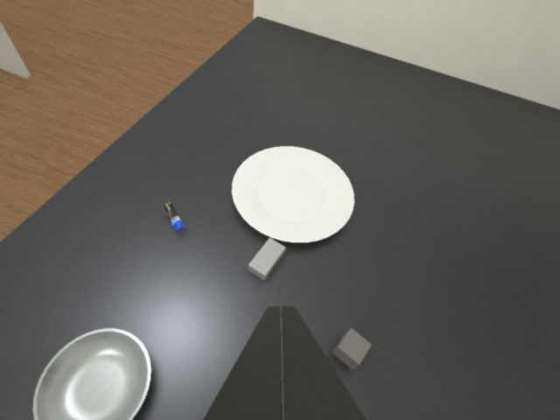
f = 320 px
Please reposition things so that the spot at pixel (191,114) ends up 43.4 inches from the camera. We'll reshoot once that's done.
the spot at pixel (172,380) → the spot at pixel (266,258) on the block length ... 7 inches
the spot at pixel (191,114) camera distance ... 24.3 inches
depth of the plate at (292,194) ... 20.5 inches
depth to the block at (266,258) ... 17.1 inches
